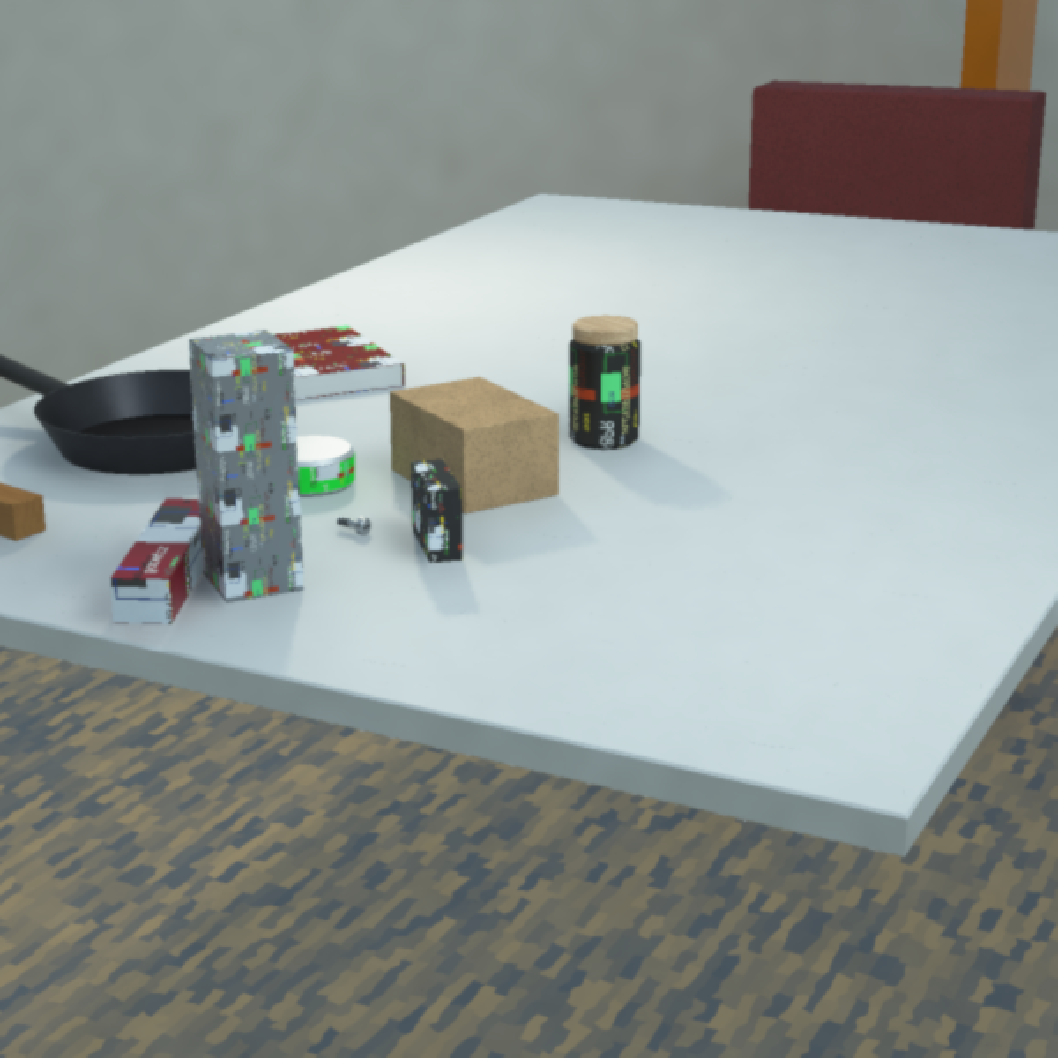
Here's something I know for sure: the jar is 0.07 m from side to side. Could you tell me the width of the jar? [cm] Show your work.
Physical size ~ 7.0 cm (your figure)
So the width is 7.0 cm.
